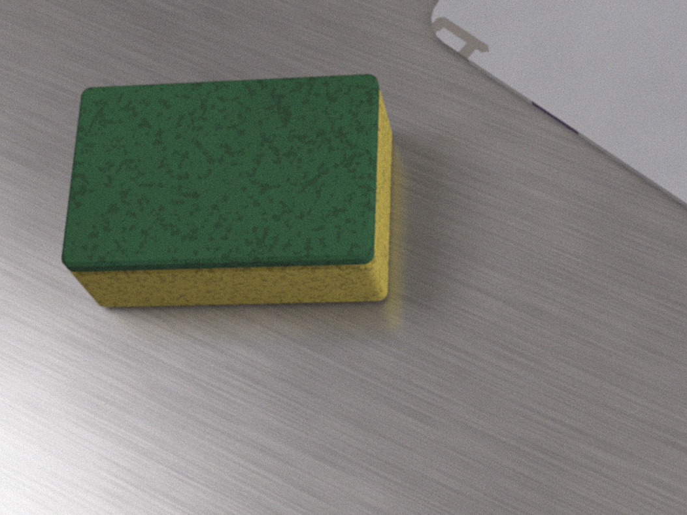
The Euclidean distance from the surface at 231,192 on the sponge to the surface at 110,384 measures 7.1 cm.
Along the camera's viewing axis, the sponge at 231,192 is 41.4 cm out.
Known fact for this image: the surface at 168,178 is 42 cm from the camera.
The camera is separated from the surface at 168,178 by 42 cm.
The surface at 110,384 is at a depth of 43.6 cm.
